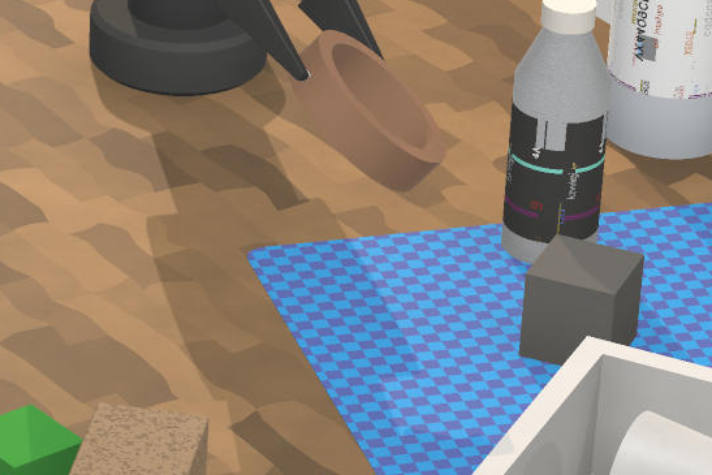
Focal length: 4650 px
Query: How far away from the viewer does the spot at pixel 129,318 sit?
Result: about 2.54 m
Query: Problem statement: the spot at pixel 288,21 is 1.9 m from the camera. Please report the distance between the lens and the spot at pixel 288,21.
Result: 1.9 m
